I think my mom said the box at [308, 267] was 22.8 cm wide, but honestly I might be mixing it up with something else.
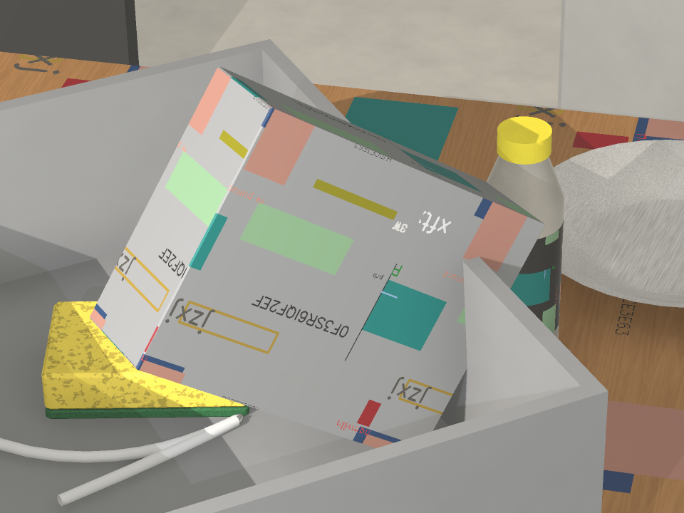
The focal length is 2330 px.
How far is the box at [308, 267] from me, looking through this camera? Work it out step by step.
Actual span ~ 19.1 cm
Opposite edges: (152, 194), (466, 355)
Span in the image = sqrt((466 - 152)**2 + (355 - 194)**2) = 353 px
Distance from the camera = focal length * actual span / span in the image = 2330 * 19.1 / 353 = 126.1 cm
